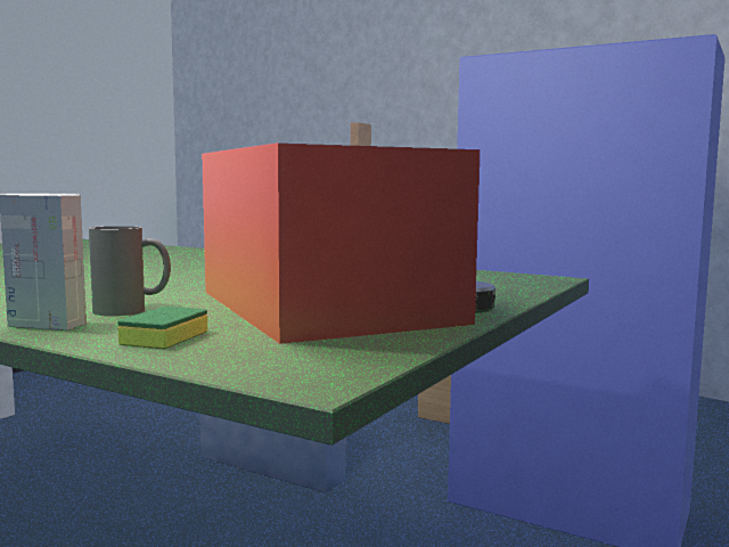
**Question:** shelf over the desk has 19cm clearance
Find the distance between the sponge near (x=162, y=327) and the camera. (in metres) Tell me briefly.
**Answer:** Looks like 0.726 m.

